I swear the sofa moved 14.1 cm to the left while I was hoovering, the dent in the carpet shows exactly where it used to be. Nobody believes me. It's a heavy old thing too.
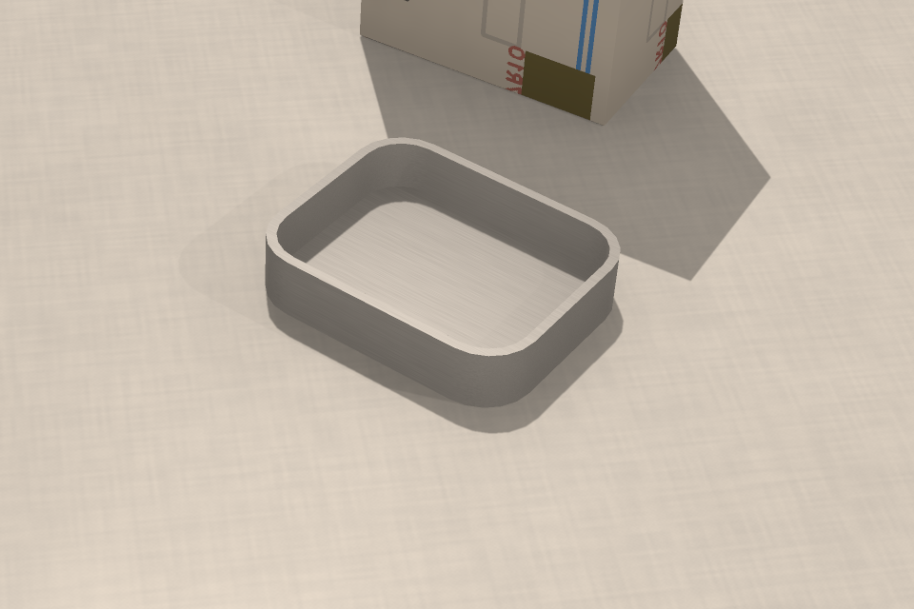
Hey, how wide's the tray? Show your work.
Distance: about 68.4 cm
Edges: (298, 197), (583, 339)
Apparent size = sqrt((583 - 298)^2 + (339 - 197)^2) = 318 px
Focal length: about 2280 px
Real size = distance * apparent size / focal length = 68.4 * 318 / 2280 = 9.5 cm
